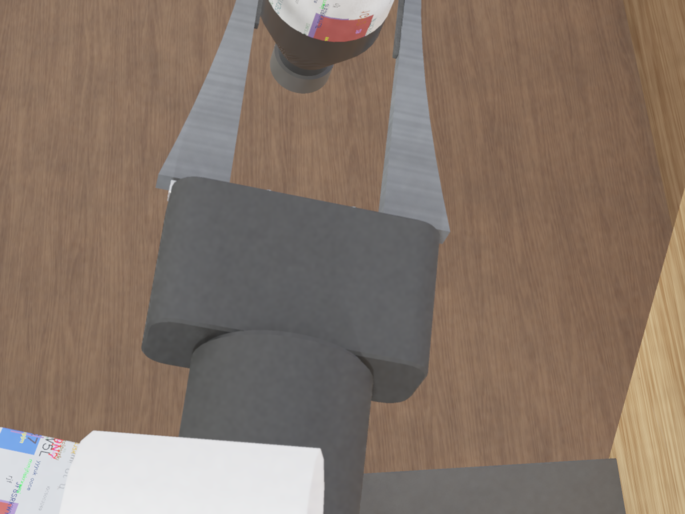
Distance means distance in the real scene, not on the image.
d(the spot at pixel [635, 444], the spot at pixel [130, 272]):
1.055 metres
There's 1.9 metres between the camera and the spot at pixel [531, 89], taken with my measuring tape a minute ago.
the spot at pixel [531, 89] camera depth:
1.9 metres
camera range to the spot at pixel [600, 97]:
1.89 metres
